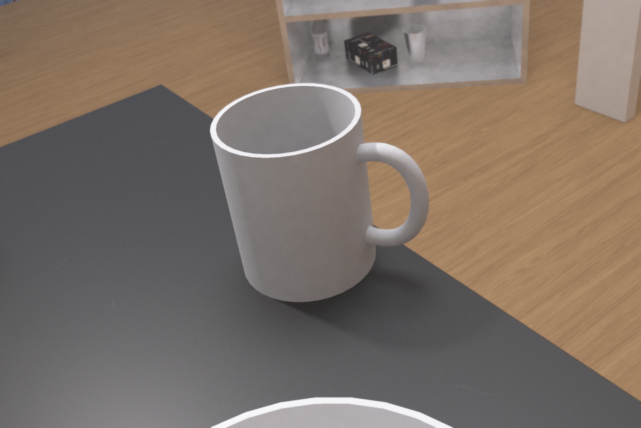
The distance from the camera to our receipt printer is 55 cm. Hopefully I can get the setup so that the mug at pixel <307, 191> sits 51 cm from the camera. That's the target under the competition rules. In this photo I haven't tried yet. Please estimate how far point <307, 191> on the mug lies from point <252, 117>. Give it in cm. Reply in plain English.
It's about 7.8 centimeters.
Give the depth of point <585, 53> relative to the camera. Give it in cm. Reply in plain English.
About 183 centimeters.
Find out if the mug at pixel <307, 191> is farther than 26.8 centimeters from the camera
yep
